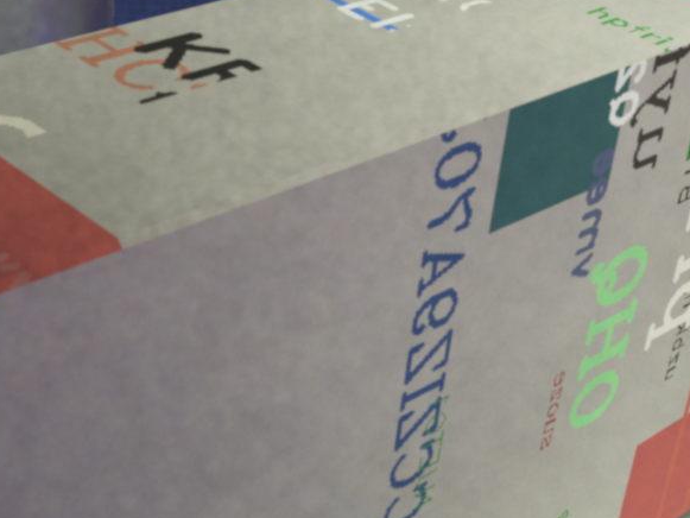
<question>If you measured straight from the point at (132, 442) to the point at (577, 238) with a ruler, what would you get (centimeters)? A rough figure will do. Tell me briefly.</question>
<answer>Around 7 centimetres.</answer>
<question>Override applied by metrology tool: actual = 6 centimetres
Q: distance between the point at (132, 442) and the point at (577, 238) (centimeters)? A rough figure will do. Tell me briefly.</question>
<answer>Straight line: 6 centimetres.</answer>
